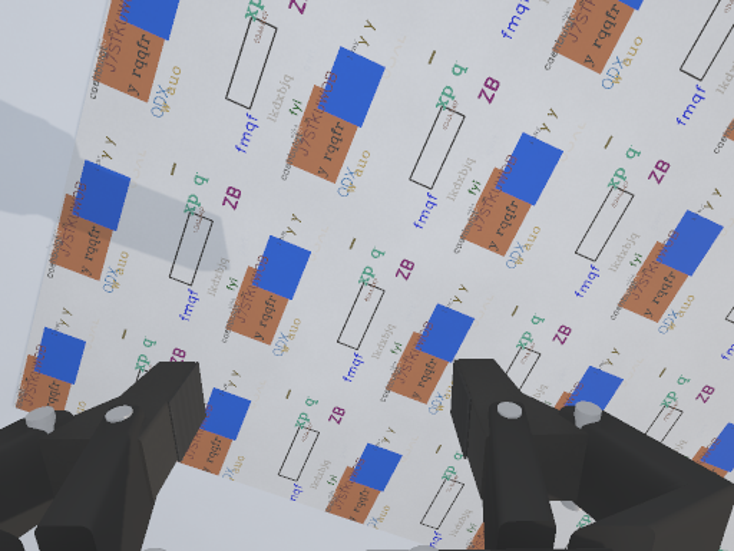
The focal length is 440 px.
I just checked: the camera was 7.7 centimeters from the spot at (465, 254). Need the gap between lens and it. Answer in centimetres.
7.7 centimeters.
